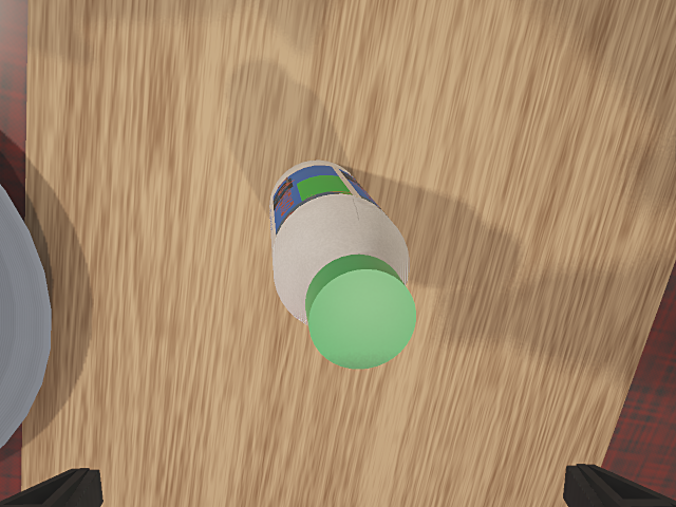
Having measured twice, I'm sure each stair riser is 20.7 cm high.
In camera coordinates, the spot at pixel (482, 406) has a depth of 33.3 cm.
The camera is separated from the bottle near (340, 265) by 15.6 cm.
